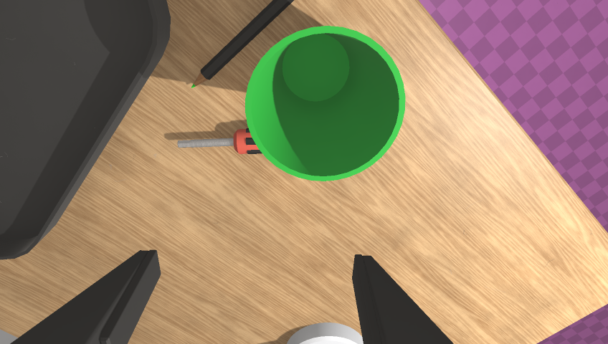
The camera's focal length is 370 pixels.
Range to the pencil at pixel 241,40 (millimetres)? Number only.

256

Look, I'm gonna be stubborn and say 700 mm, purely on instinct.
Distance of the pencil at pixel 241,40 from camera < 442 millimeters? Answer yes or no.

Yes.

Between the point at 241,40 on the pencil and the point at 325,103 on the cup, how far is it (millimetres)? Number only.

73

